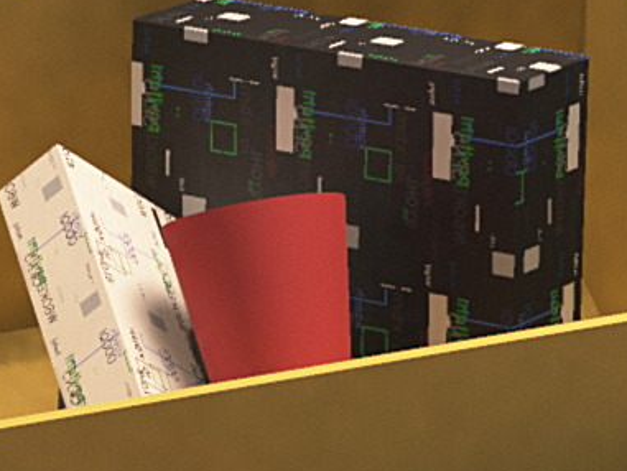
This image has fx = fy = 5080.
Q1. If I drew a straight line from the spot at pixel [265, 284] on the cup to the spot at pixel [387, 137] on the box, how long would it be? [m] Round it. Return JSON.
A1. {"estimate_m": 0.1}

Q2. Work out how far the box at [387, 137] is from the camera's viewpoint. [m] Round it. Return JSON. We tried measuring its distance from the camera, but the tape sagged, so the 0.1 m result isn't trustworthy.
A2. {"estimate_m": 2.3}

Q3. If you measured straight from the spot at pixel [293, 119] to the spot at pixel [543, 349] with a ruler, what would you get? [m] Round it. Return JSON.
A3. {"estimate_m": 0.2}

